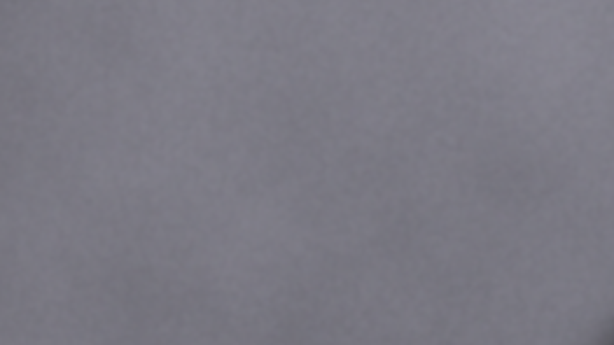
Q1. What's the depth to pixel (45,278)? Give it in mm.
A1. 120

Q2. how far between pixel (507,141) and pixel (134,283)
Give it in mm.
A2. 51

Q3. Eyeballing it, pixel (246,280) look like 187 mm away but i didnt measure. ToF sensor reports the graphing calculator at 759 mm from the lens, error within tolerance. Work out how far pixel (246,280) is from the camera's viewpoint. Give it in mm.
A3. 120

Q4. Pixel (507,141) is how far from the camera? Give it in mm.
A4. 117

